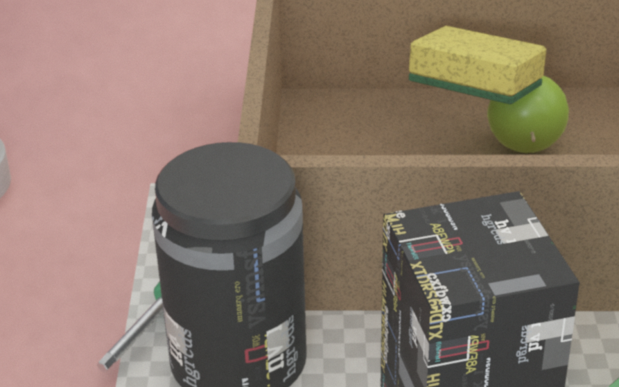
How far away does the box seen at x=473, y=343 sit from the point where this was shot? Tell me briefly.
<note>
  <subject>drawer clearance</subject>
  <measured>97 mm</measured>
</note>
Around 582 mm.
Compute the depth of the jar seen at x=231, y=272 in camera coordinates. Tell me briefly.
Looks like 710 mm.
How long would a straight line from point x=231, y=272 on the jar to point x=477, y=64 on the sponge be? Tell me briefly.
Around 302 mm, point to point.
